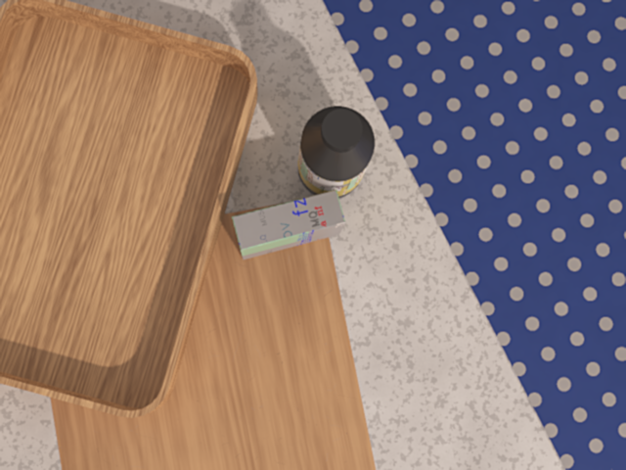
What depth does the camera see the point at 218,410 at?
That's 78.7 cm.
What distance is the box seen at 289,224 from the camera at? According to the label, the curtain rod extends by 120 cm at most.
Roughly 74 cm.
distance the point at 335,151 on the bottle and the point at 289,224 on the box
Just about 8 cm.
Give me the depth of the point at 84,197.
The point at 84,197 sits about 80.3 cm away.
